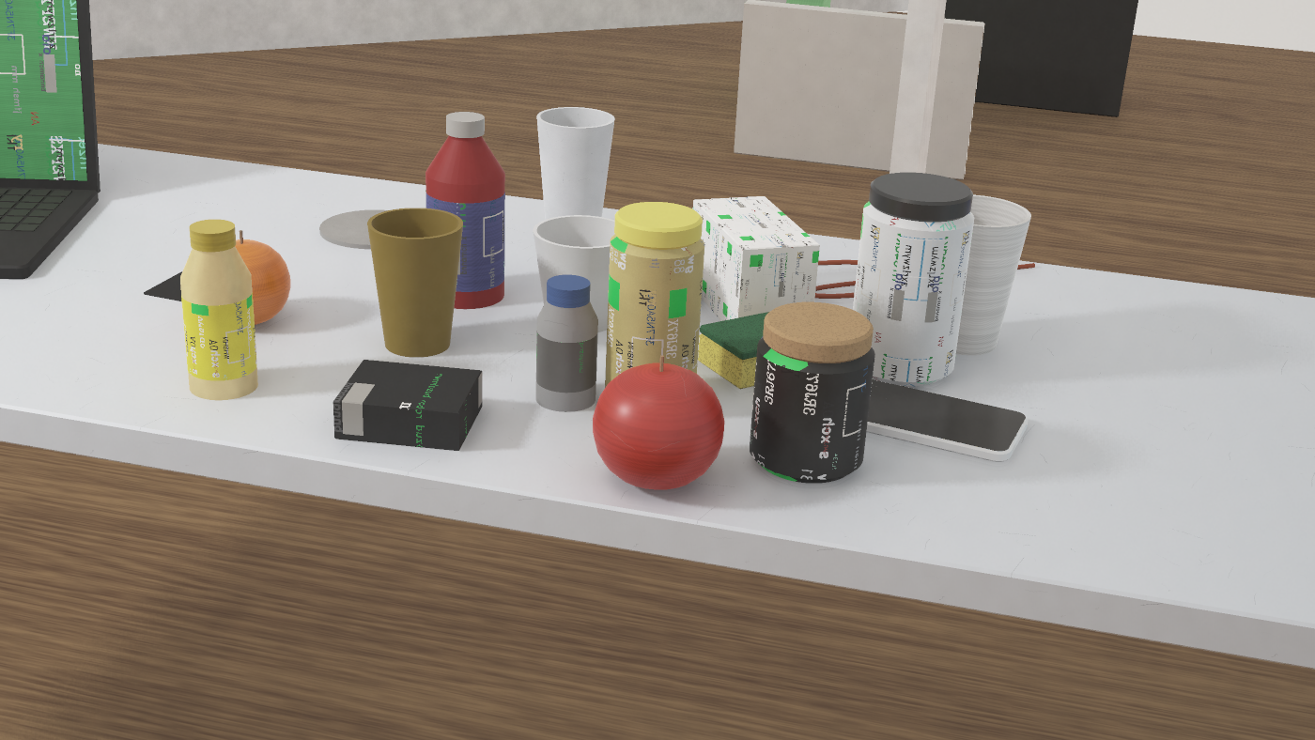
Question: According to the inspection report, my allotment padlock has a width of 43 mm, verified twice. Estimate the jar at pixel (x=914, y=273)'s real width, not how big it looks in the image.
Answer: 78 mm

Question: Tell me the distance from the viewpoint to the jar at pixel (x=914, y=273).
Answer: 1124 mm

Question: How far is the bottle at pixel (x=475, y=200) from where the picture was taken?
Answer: 1228 mm

